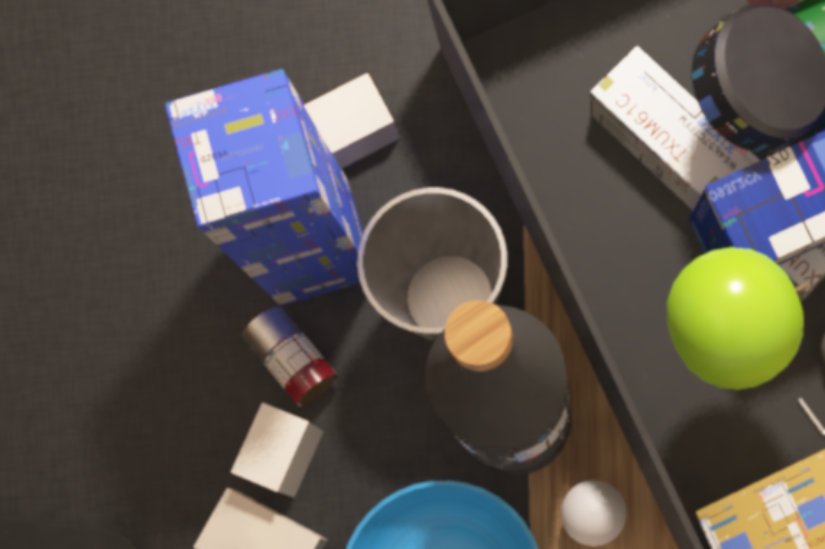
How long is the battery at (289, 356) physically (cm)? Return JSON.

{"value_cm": 6.6}

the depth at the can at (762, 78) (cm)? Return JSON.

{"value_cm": 80.2}

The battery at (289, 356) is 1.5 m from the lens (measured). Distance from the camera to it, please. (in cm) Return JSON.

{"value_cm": 150}

